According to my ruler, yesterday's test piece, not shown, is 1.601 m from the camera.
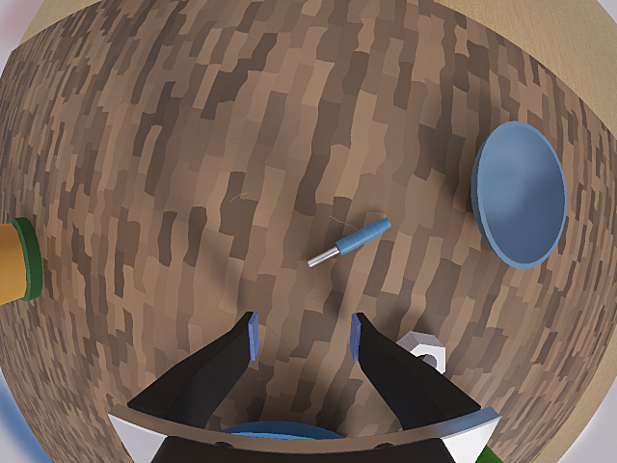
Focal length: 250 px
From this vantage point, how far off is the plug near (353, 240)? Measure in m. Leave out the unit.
0.125
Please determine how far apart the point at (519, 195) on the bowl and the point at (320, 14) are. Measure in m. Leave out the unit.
0.176
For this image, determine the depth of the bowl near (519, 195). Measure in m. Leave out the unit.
0.123
